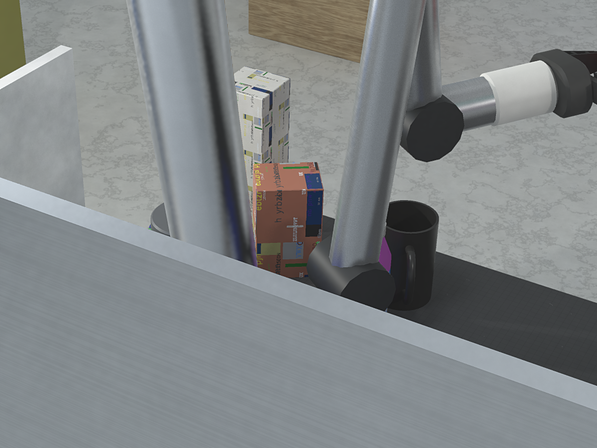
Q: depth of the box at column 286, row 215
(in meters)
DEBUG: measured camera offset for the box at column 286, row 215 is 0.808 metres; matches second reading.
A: 0.808 metres
